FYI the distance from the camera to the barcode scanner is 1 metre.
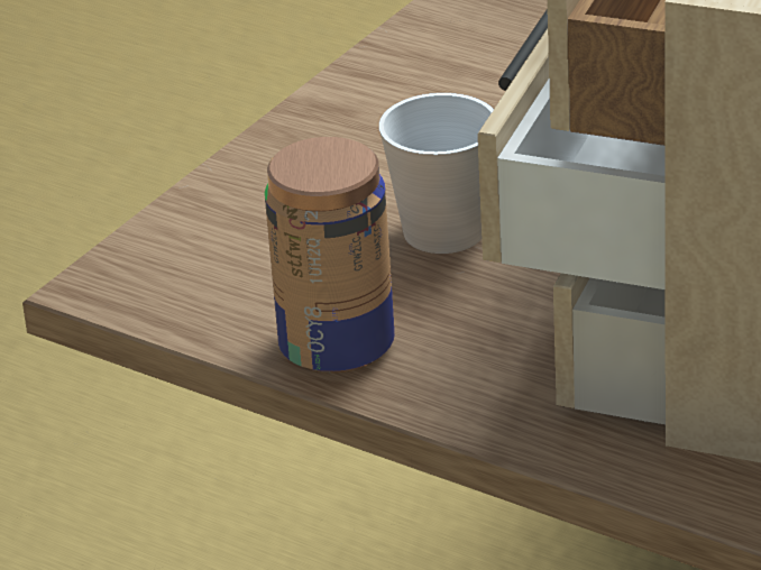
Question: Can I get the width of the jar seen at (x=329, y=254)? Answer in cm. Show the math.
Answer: Distance ≈ 174.3 cm
Edge pixels: (271, 258), (388, 250)
Size in pixels = √((388 − 271)² + (258 − 250)²) = 117 px
Focal length ≈ 2660 px
Actual size = distance × size in pixels ÷ focal length = 174.3 × 117 ÷ 2660 = 7.7 cm
